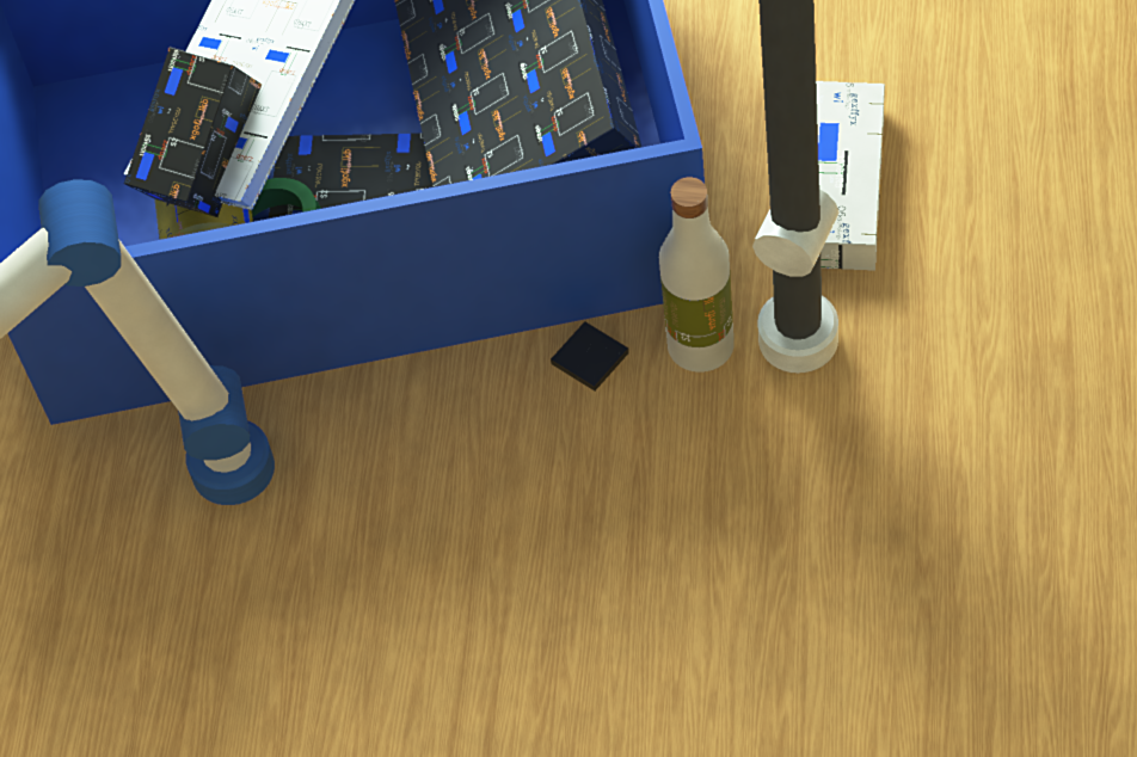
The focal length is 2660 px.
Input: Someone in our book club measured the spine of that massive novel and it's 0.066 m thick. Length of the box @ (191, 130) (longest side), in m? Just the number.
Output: 0.13
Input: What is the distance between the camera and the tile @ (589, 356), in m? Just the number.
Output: 2.38
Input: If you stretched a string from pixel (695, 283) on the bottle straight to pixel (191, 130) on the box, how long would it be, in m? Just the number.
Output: 0.45
